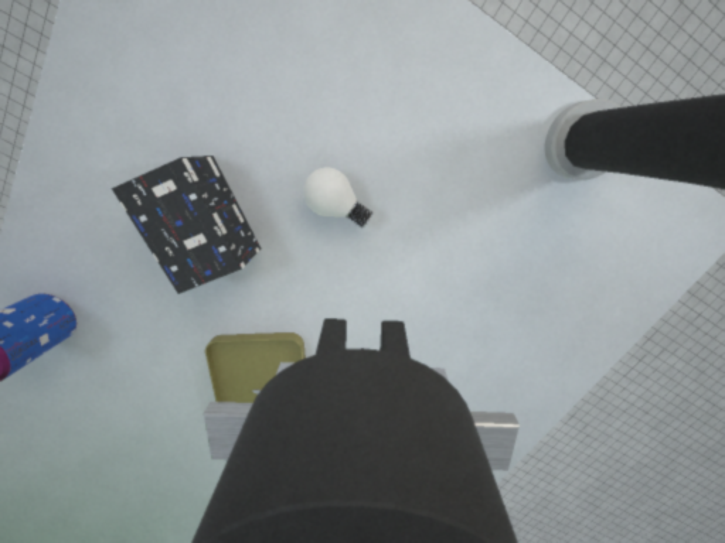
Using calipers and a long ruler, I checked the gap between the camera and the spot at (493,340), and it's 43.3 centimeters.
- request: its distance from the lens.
43.3 centimeters

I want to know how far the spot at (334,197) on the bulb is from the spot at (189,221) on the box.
roughly 13.2 centimeters

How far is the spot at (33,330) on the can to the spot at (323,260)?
roughly 30.9 centimeters

